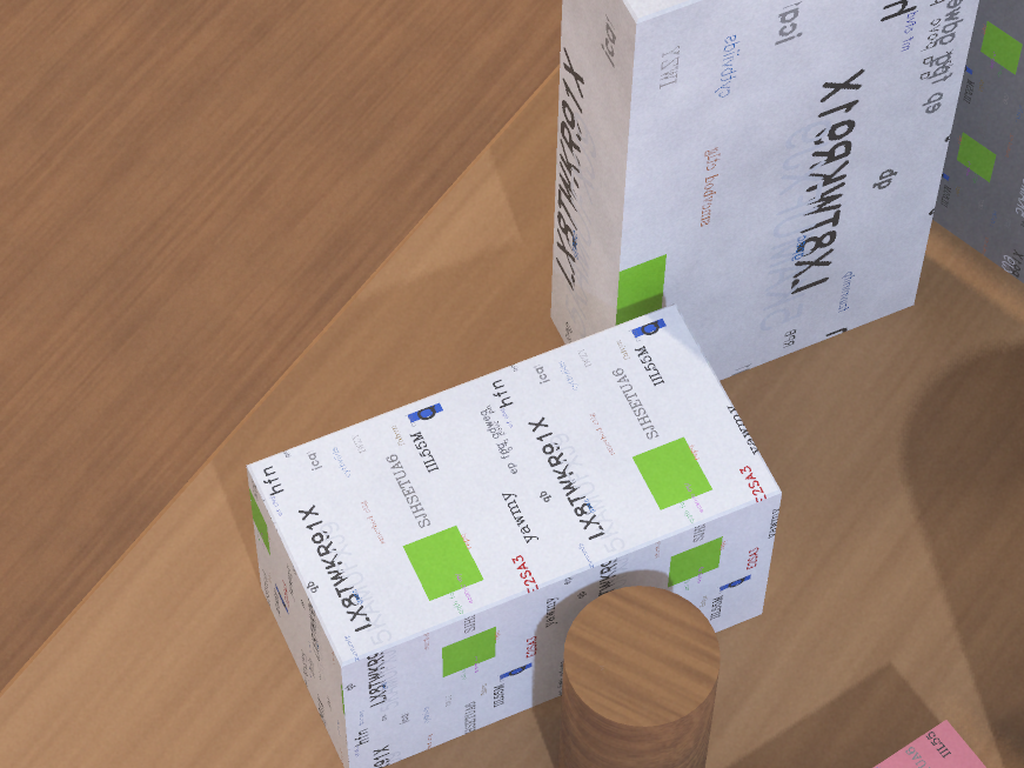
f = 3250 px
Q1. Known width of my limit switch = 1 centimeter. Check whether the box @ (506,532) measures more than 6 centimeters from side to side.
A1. Yes

